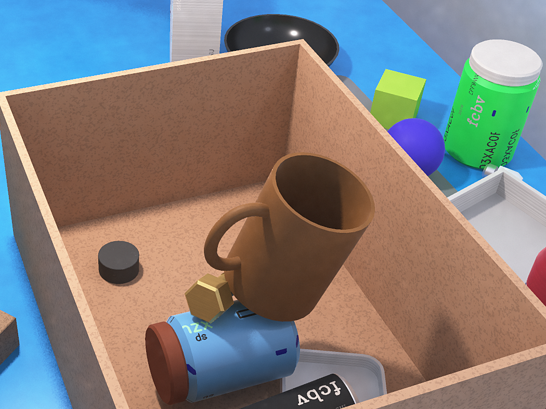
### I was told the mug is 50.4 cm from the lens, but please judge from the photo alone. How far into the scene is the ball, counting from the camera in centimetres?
91.5 cm

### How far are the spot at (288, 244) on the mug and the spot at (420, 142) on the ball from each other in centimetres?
35 cm

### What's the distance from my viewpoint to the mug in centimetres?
62.5 cm

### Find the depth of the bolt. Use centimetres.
66.8 cm

